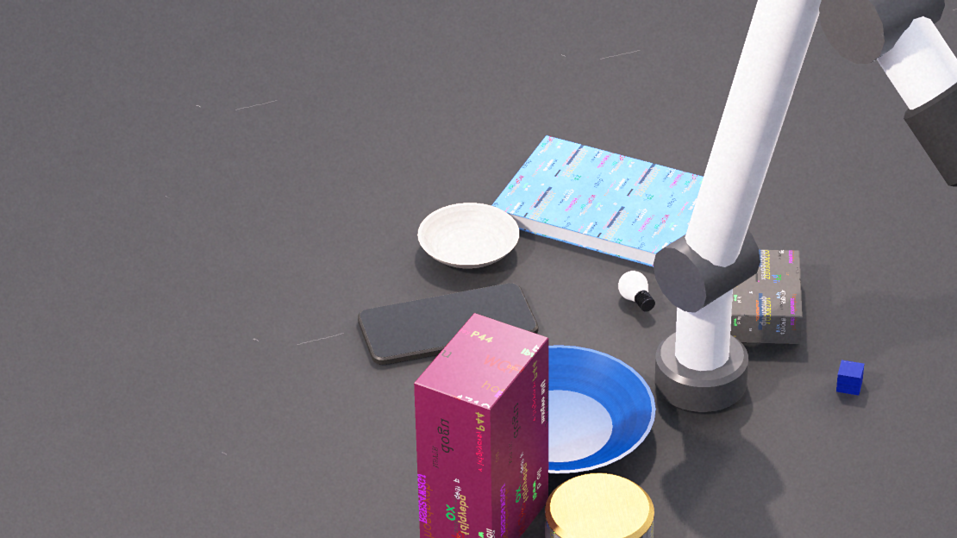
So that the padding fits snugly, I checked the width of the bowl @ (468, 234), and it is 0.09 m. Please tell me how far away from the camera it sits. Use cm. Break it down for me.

True span ≈ 9.0 cm (as stated)
Opposite edges: (418, 235), (518, 235)
Span in pixels = 518 - 418 = 100 px
Focal length ≈ 2730 px
Depth = focal length * true span / span in pixels = 2730 * 9.0 / 100 = 245.7 cm
